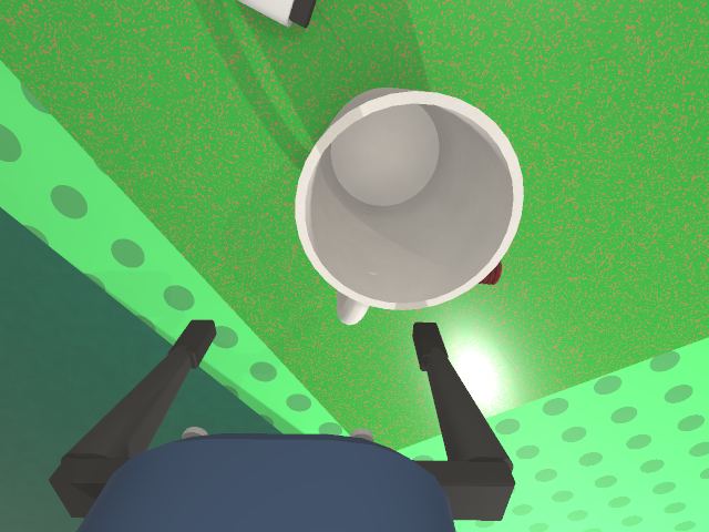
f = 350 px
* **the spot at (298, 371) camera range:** 29.3 cm
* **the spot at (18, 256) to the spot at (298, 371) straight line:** 152.8 cm
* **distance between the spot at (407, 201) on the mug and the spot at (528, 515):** 40.8 cm
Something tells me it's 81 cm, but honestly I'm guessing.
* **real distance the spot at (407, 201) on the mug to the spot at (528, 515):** 40.8 cm
